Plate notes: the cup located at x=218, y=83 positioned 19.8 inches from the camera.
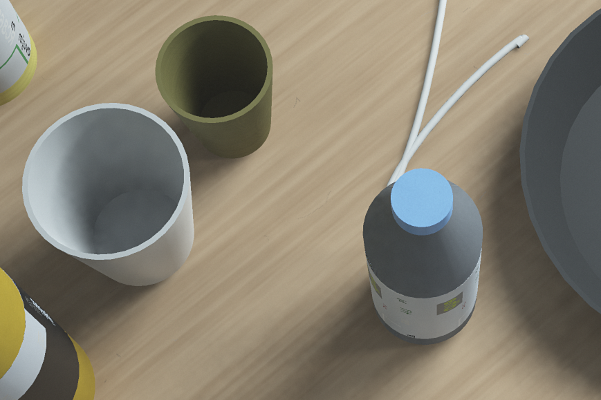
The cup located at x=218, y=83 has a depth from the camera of 19.8 inches.
